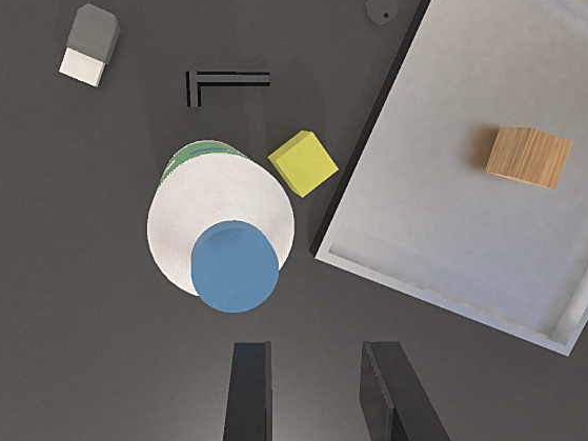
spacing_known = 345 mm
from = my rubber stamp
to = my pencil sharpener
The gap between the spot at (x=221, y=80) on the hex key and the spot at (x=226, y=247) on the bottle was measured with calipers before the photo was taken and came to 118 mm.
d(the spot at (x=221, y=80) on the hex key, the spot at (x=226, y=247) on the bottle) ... 118 mm
